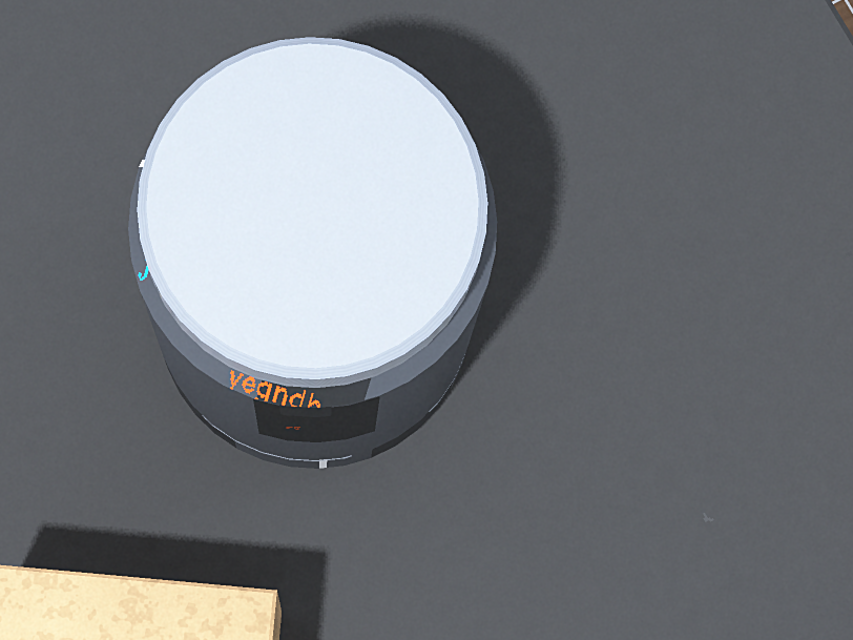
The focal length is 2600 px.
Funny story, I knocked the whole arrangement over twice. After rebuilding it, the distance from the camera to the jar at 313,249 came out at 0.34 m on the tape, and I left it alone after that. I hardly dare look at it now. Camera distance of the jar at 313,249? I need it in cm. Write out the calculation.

Distance ≈ 34.0 cm (your figure)
There's nothing to calculate: the depth is 34.0 cm.
